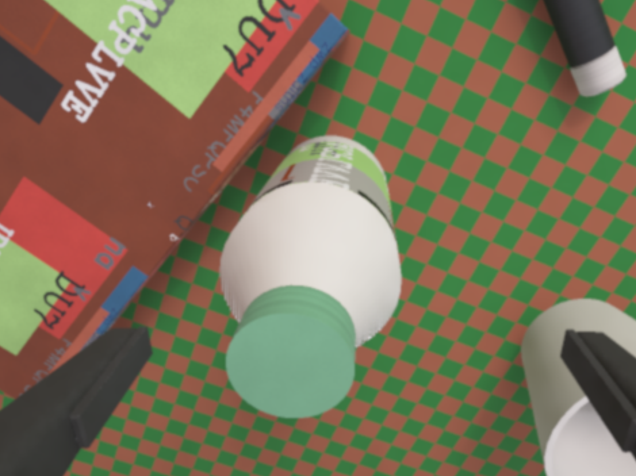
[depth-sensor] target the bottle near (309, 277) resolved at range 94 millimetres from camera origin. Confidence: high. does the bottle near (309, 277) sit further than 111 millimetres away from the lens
no
